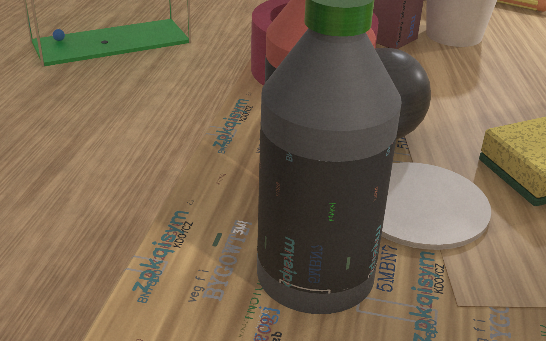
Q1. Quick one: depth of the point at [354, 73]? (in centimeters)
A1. around 30.8 centimeters

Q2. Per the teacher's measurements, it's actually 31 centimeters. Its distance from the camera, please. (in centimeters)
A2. 31 centimeters

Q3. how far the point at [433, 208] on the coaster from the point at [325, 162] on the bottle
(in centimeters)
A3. around 15.2 centimeters

